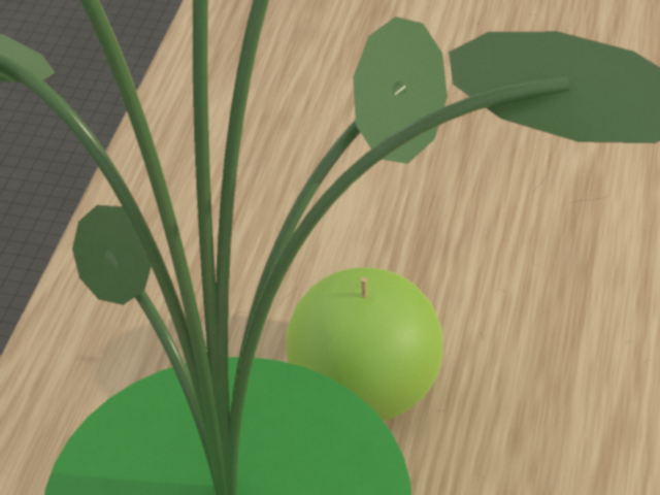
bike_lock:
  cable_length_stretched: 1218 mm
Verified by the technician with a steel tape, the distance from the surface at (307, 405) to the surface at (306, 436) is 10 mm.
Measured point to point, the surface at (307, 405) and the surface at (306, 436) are 10 mm apart.
